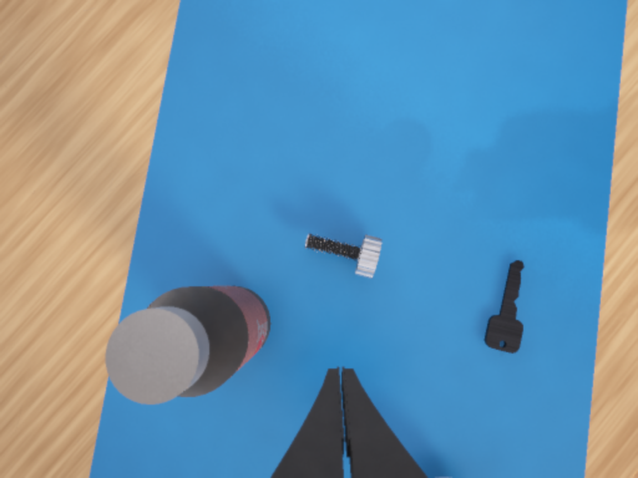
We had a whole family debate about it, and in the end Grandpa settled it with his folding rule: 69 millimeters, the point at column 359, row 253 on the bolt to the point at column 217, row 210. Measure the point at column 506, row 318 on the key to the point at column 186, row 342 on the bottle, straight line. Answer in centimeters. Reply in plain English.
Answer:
I get 14.6 centimeters.
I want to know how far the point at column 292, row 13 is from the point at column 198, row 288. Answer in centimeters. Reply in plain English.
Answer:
14.9 centimeters
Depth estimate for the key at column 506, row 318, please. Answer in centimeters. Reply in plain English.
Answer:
It's 20.1 centimeters away.
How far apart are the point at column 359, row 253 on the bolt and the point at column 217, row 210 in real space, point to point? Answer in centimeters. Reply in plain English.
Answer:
I'll go with the given 6.9 centimeters.
